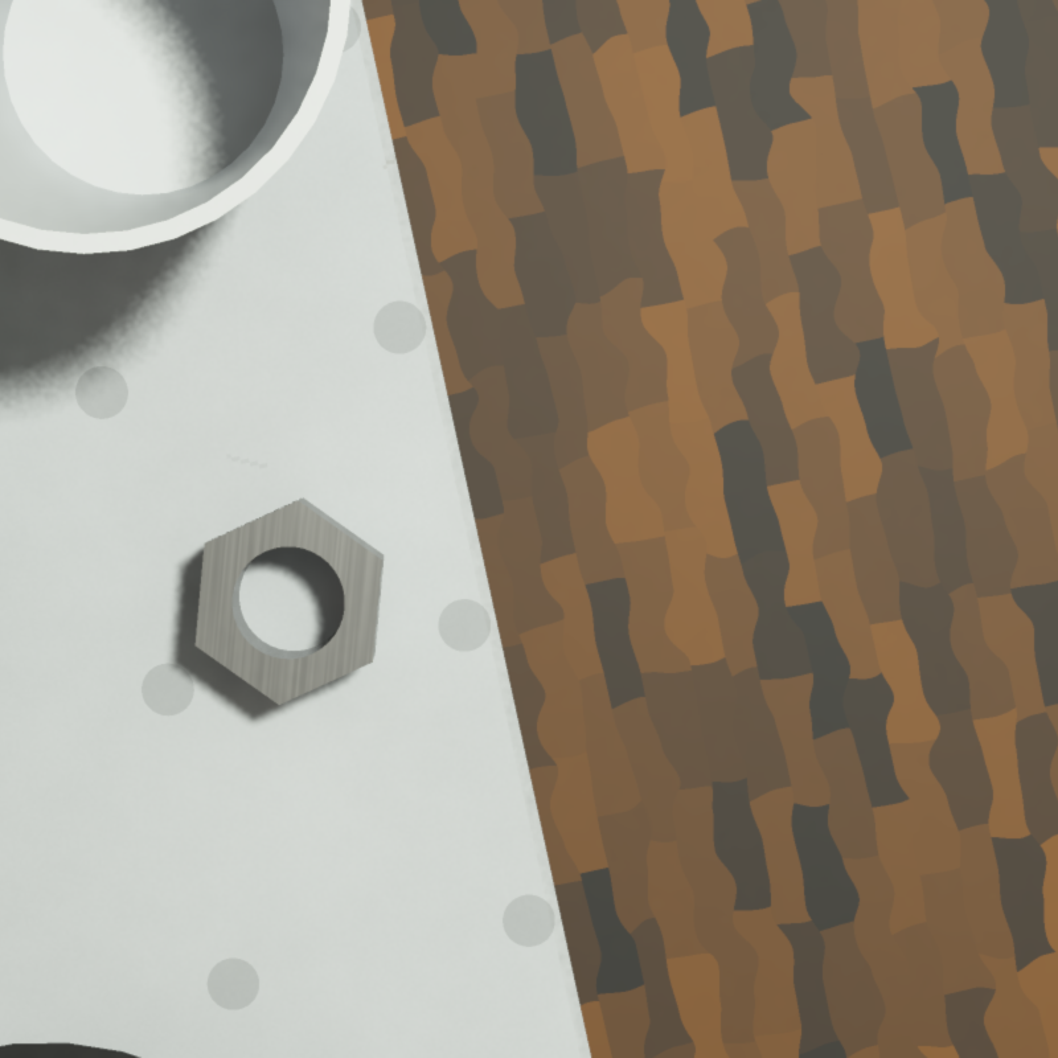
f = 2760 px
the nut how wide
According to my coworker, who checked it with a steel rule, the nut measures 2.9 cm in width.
2.9 cm
